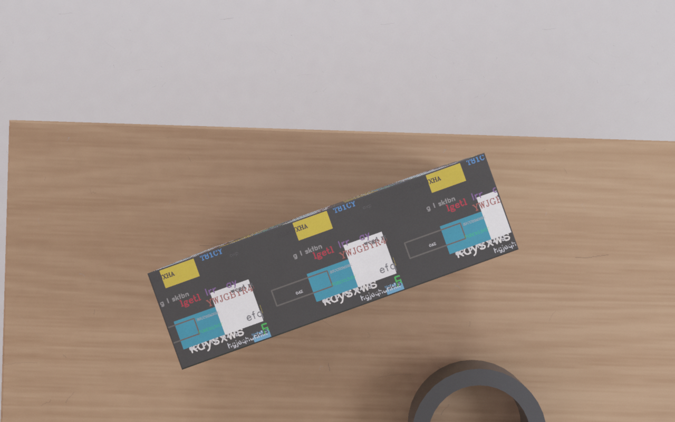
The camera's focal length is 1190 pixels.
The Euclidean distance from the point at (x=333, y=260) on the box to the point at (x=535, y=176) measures 31.8 centimetres.
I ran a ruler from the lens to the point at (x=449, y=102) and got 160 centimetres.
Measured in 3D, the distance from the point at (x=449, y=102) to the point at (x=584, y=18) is 21.4 centimetres.
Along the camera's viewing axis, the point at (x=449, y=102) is 160 centimetres out.
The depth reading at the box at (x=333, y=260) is 63.7 centimetres.
